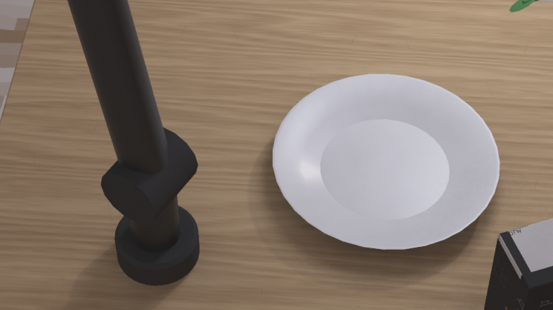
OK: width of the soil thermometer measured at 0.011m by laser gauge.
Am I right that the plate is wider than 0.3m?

no

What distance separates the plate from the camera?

1.43m

